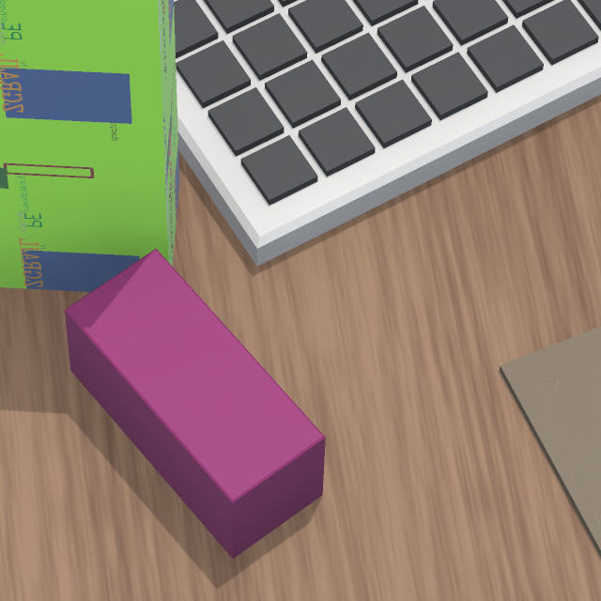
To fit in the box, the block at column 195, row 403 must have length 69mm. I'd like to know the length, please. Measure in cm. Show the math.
Depth ~ 84.2 cm
Endpoints: (97, 287), (293, 515)
Apparent span = sqrt((293 - 97)**2 + (515 - 287)**2) = 301 px
Focal length ~ 3100 px
Physical span = depth * apparent span / focal length = 84.2 * 301 / 3100 = 8.2 cm
